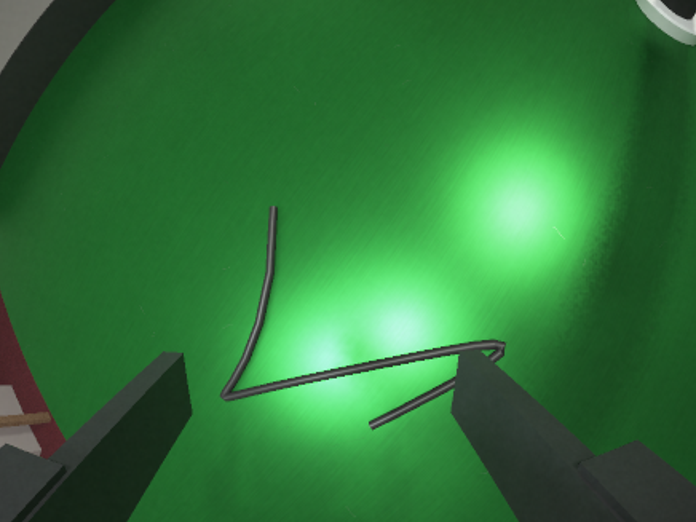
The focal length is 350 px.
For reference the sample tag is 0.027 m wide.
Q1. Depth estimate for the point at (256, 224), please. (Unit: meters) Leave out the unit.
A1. 0.247

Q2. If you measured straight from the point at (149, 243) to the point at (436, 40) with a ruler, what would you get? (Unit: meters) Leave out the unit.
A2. 0.301

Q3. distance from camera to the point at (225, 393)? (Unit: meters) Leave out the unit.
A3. 0.22

